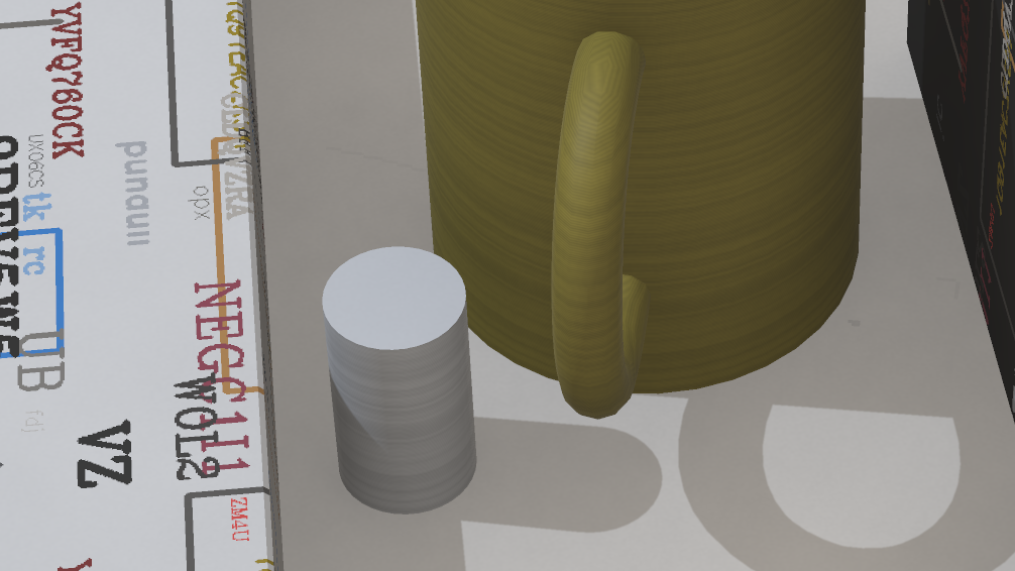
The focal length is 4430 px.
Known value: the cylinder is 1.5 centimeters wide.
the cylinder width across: 1.5 centimeters
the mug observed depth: 47.3 centimeters
